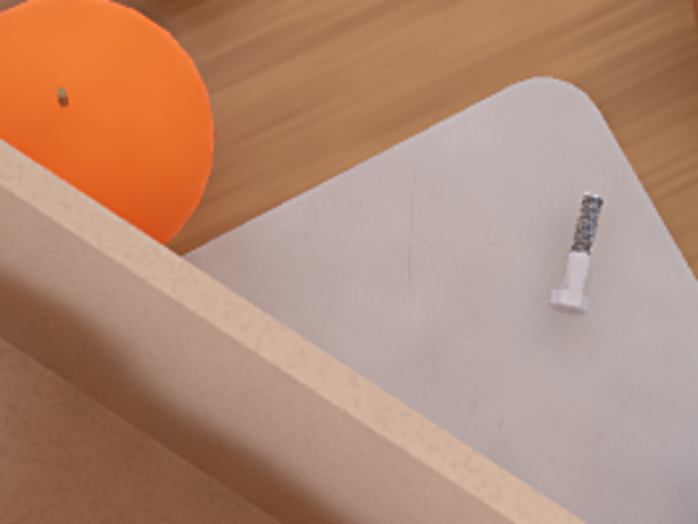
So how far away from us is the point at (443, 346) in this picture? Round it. 0.89 metres.
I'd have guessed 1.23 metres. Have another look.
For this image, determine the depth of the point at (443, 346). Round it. 0.89 metres.
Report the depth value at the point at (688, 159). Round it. 0.9 metres.
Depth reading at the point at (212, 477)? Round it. 0.88 metres.
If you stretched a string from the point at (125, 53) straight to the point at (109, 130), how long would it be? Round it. 0.02 metres.
